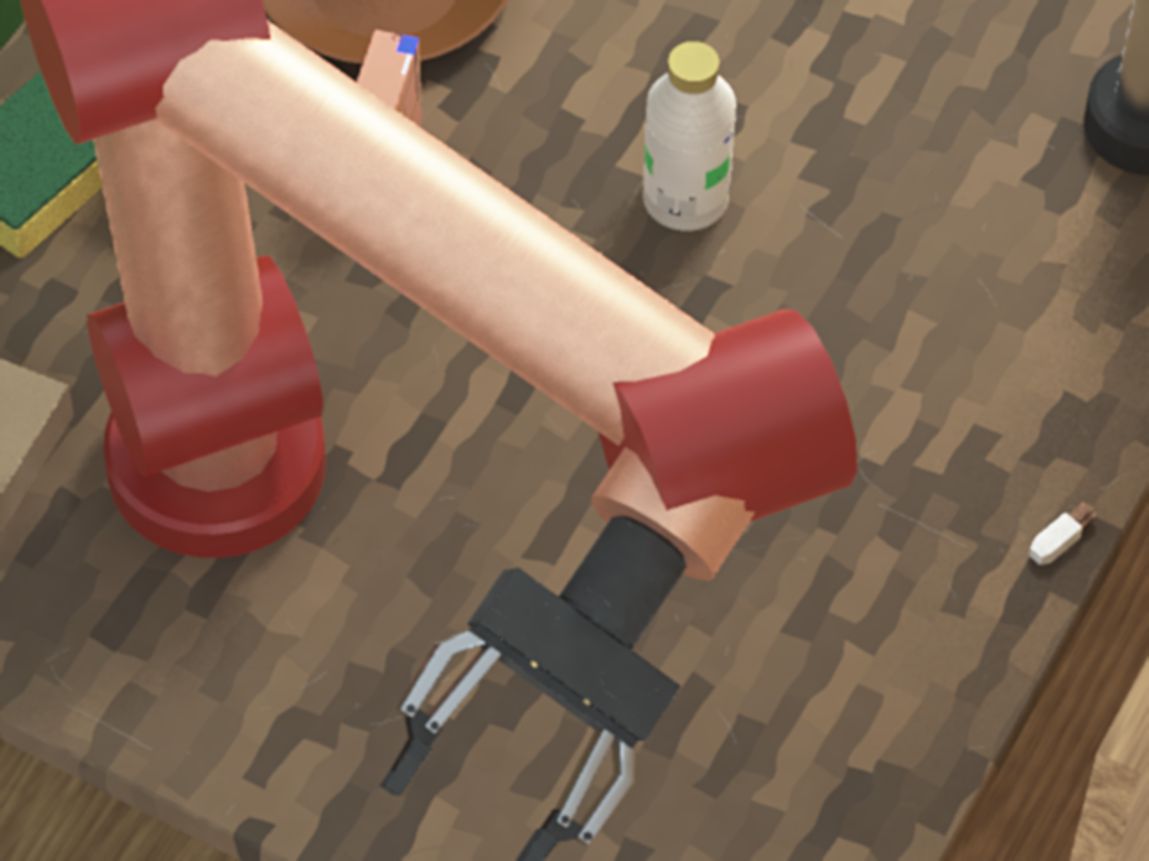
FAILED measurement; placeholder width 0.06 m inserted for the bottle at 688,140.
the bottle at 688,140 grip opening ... 0.05 m
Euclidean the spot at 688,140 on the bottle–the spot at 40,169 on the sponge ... 0.4 m
